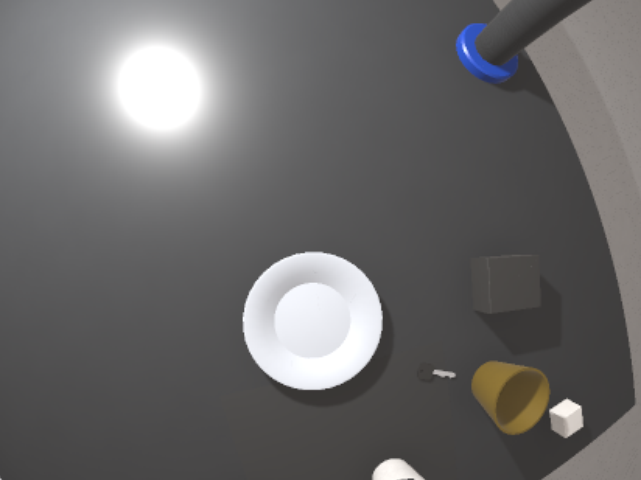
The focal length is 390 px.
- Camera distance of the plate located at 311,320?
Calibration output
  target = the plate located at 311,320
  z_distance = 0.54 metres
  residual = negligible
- 0.54 metres
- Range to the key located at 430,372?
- 0.556 metres
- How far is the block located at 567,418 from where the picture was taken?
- 0.537 metres
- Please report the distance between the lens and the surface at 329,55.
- 0.571 metres
